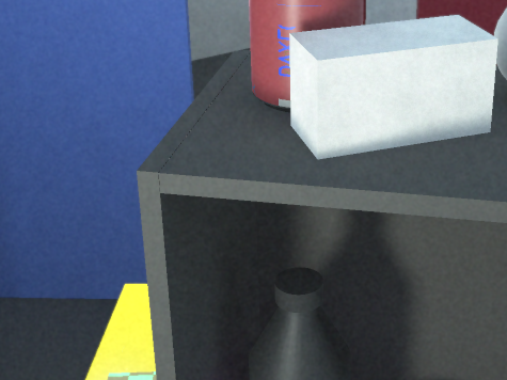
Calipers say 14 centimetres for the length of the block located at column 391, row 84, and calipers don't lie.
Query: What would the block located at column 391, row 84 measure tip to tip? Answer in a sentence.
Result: It's 14 centimetres long.
